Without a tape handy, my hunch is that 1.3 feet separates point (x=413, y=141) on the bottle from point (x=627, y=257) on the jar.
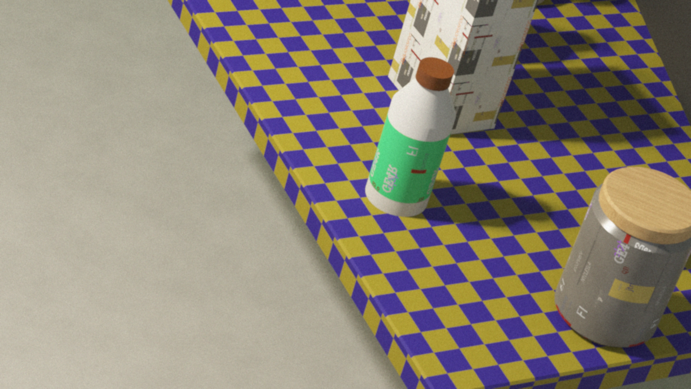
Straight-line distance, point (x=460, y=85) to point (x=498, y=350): 0.9 feet.
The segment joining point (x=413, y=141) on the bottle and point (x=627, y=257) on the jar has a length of 0.7 feet.
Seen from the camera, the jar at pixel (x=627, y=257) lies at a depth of 4.8 feet.
